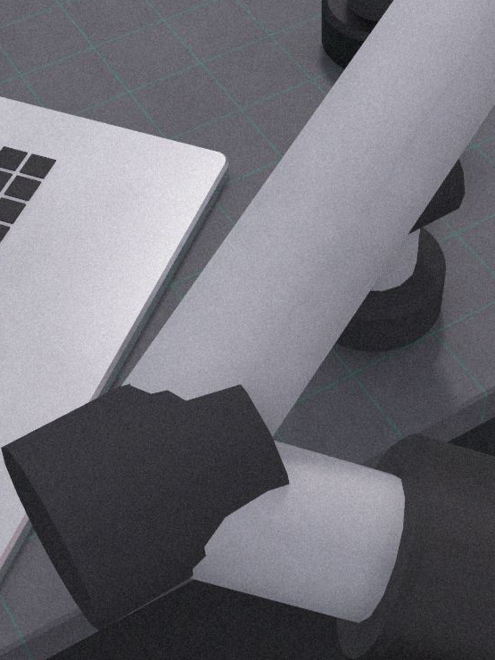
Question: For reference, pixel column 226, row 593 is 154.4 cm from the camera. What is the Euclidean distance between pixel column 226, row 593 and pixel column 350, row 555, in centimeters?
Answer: 121.7 cm

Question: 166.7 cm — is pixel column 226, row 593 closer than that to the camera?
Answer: yes

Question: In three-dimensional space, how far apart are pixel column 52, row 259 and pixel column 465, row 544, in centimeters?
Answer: 41.4 cm

